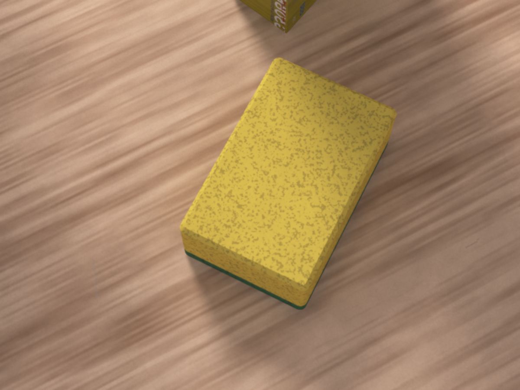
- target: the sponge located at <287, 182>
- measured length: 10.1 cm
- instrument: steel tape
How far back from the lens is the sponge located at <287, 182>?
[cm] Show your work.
True span ≈ 10.1 cm, as given
Endpoints: (236, 279), (335, 82)
Span in pixels = √((335 - 236)² + (279 - 82)²) = 220 px
Focal length ≈ 1030 px
Depth = focal length · true span / span in pixels = 1030 · 10.1 / 220 = 47.3 cm
